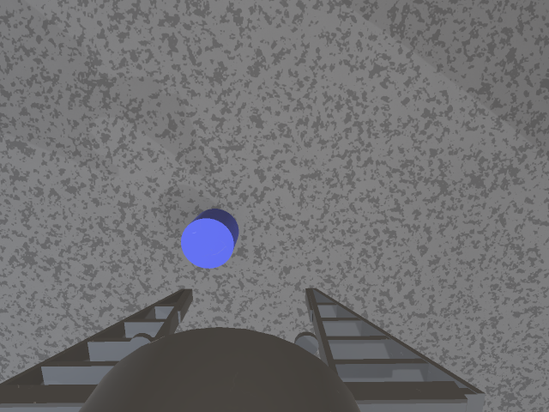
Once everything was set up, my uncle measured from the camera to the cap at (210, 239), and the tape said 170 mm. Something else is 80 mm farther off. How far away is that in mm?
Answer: 250
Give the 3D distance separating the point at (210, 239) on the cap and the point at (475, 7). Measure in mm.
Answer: 200
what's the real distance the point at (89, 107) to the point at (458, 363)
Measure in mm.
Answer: 306
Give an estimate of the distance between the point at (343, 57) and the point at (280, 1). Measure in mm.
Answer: 47
